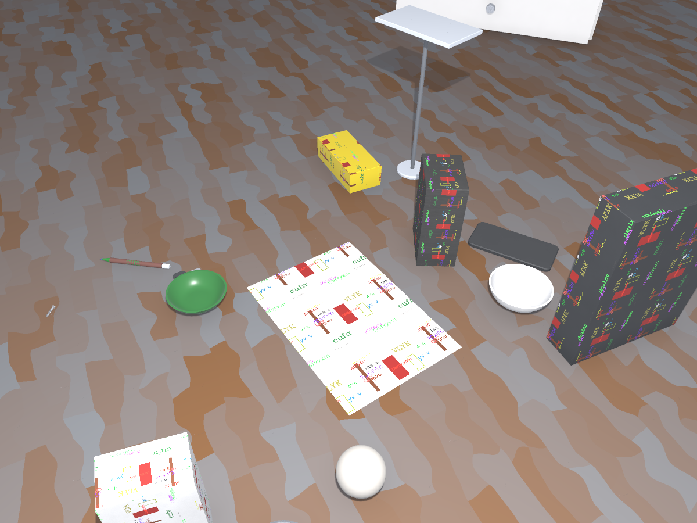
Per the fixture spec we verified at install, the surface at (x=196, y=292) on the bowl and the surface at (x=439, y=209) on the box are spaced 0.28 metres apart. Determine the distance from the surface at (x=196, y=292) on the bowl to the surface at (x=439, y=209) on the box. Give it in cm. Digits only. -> 28
